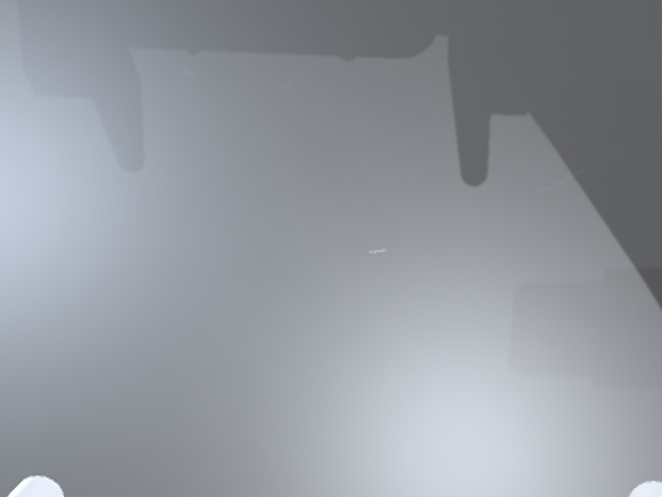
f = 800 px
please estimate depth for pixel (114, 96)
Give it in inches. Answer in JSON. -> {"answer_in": 8.9}
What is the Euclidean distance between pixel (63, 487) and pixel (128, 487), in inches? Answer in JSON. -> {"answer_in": 0.8}
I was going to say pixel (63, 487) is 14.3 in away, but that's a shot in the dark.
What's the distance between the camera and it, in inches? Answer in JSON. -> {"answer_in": 9.5}
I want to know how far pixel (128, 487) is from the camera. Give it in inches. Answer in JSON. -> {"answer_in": 9.5}
